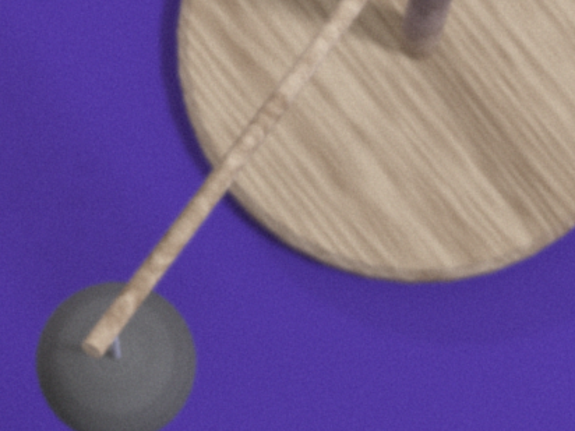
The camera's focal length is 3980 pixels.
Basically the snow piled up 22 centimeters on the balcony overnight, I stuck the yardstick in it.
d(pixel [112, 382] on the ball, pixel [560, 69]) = 30 centimeters
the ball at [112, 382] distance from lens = 96.5 centimeters
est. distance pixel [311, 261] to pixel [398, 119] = 5.1 centimeters
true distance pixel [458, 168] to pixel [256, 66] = 6.9 centimeters
